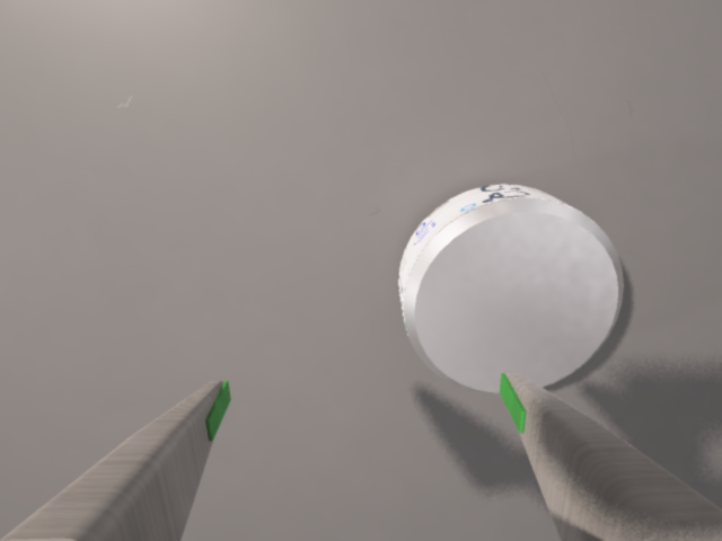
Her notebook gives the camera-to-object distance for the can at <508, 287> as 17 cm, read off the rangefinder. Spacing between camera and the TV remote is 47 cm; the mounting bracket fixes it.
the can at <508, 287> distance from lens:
17 cm
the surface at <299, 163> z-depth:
19 cm
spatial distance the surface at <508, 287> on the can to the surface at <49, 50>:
20 cm
